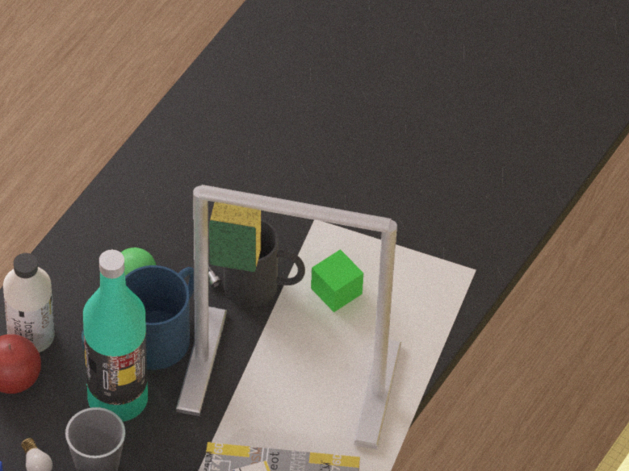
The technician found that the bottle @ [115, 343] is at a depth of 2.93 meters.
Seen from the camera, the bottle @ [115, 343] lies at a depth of 2.93 meters.
